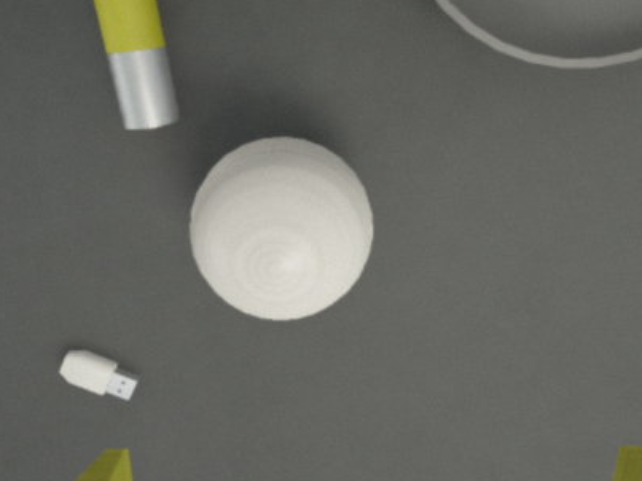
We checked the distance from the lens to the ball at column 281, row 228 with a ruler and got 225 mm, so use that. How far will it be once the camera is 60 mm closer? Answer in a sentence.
That comes to 165 mm.
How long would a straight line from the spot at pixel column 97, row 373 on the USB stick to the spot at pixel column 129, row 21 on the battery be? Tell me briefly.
Straight line: 221 mm.
